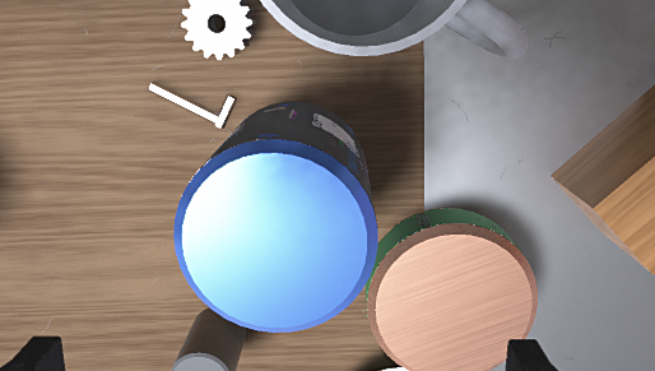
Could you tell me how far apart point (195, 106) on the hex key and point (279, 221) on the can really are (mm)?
roughly 119 millimeters
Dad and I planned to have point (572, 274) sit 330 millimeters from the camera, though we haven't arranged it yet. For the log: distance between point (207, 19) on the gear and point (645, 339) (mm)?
roughly 291 millimeters
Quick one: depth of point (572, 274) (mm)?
roughly 350 millimeters
